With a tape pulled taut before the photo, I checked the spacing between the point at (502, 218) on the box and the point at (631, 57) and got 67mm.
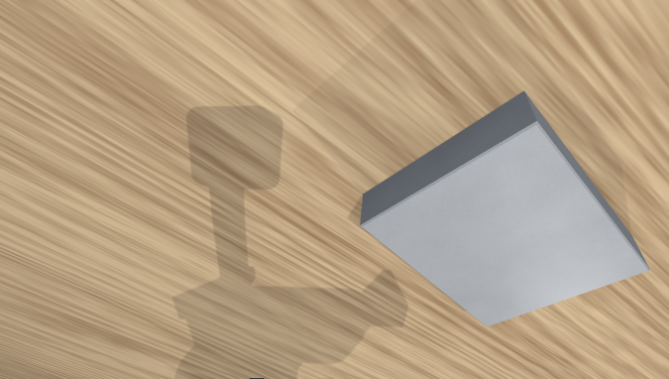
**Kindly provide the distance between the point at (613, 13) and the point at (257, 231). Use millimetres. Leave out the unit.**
167

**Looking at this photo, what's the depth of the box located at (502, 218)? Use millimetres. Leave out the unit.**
161

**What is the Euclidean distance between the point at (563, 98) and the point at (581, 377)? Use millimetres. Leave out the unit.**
216

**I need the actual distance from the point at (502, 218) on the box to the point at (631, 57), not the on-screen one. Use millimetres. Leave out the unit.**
67

